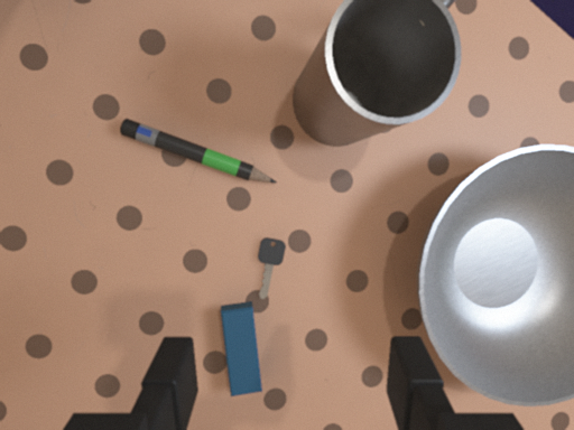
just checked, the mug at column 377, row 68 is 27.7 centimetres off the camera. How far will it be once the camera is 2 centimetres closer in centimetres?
It works out to 25.7 centimetres.
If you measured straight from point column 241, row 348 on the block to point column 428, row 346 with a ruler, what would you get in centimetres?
15.1 centimetres
